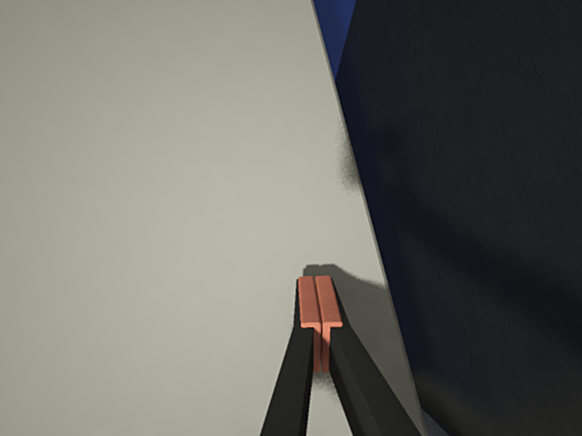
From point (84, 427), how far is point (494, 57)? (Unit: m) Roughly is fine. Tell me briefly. The 3D distance between point (84, 427) and point (494, 57) comes to 0.51 metres.
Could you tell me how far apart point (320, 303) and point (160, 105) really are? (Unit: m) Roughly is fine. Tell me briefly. The straight-line distance between point (320, 303) and point (160, 105) is 0.13 metres.
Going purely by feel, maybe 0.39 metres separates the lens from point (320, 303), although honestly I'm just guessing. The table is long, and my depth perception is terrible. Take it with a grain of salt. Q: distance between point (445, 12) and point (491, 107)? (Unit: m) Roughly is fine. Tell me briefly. Measured point to point, point (445, 12) and point (491, 107) are 0.17 metres apart.
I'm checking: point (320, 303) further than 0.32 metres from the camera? No
